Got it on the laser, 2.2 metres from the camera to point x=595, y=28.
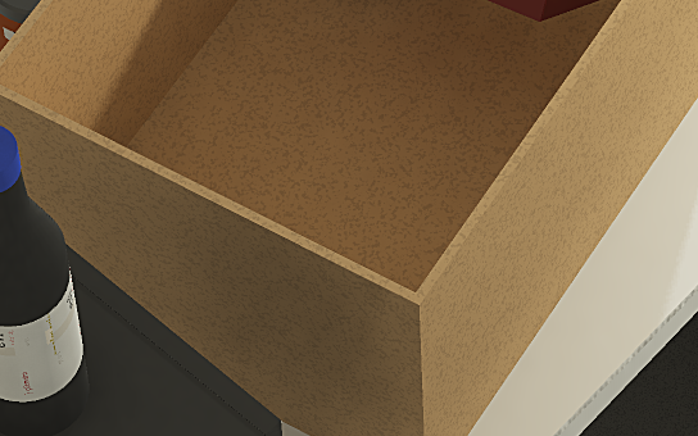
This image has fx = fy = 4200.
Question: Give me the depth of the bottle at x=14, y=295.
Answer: 1.7 metres

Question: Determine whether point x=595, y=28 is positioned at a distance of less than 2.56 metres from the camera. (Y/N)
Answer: Y

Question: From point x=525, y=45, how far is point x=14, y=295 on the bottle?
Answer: 0.56 metres

